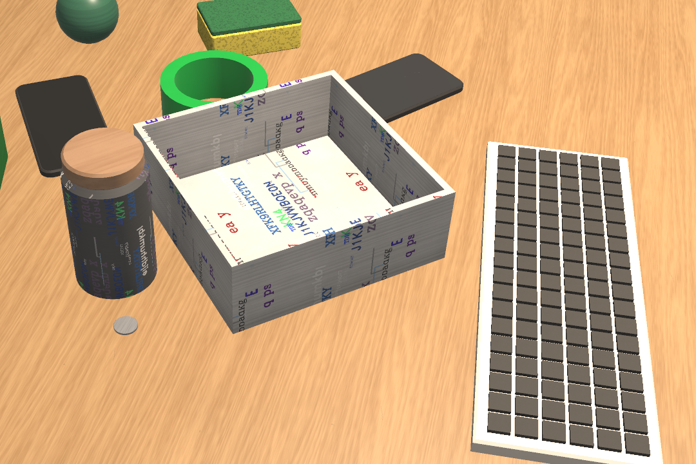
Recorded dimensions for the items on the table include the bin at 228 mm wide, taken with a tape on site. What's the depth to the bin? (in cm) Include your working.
Actual size ~ 22.8 cm, as given
Opposite edges: (168, 234), (410, 147)
Size in pixels = sqrt((410 - 168)**2 + (234 - 147)**2) = 257 px
Focal length ~ 1040 px
Distance = focal length * actual size / size in pixels = 1040 * 22.8 / 257 = 92.3 cm
